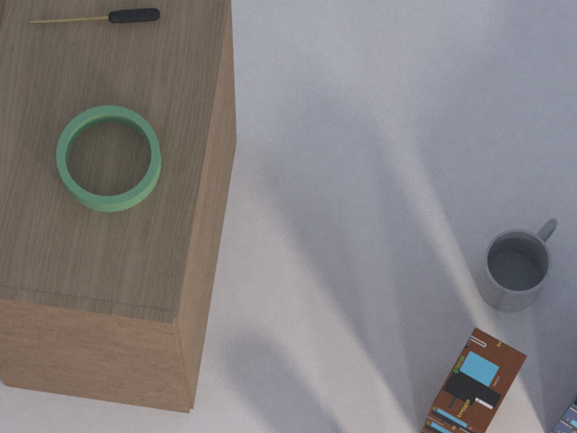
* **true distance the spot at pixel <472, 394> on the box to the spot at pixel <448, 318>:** 0.22 metres
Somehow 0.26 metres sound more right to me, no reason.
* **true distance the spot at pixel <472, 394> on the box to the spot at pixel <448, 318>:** 0.22 metres
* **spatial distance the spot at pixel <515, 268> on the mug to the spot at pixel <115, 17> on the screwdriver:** 0.61 metres
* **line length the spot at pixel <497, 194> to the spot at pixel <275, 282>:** 0.26 metres
